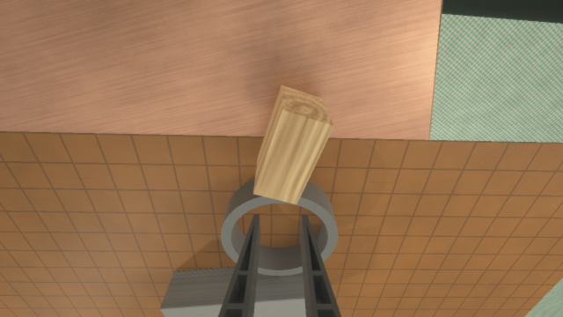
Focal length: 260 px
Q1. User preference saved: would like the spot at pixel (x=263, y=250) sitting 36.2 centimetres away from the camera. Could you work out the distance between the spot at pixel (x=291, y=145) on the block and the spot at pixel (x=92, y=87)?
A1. 13.3 centimetres

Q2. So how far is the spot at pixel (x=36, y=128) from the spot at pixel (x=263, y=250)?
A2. 19.3 centimetres

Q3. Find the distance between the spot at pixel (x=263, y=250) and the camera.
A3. 23.5 centimetres

